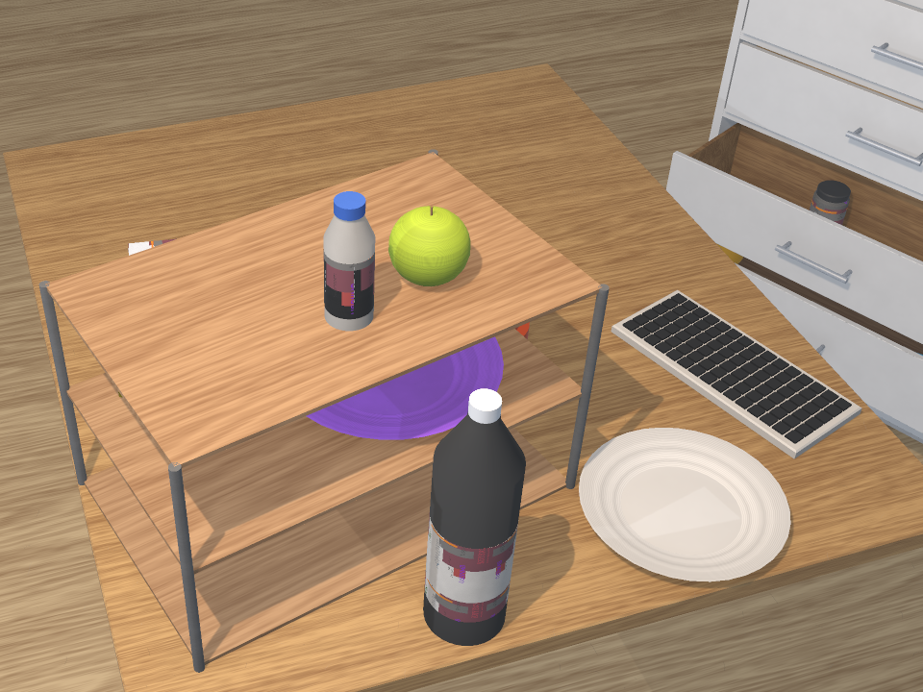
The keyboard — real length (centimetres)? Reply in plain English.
Along its longest axis, the keyboard measures 30 centimeters.
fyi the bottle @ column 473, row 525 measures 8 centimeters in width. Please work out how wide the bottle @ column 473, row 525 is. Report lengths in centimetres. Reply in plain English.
The span of the bottle @ column 473, row 525 from edge to edge is 8 centimeters.
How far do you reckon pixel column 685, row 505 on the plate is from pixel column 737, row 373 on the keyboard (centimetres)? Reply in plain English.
From pixel column 685, row 505 on the plate to pixel column 737, row 373 on the keyboard it is 23 centimeters.
